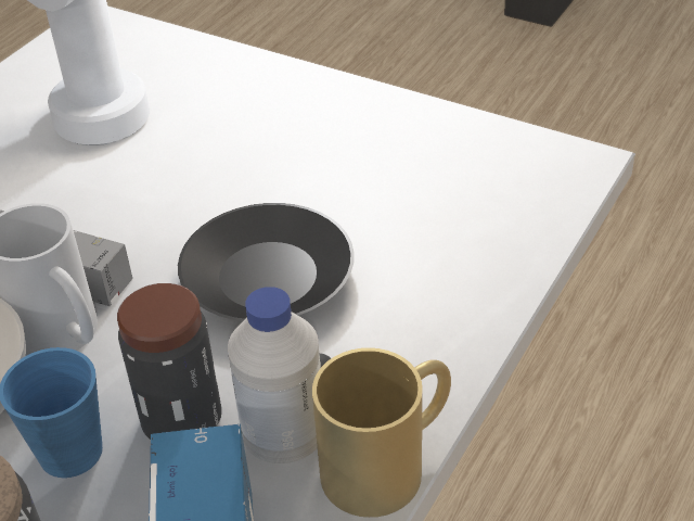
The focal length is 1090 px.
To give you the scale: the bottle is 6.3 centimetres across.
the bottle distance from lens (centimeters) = 79.4
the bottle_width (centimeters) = 6.3
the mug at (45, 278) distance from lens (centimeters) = 89.7
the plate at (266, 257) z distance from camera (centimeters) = 103.5
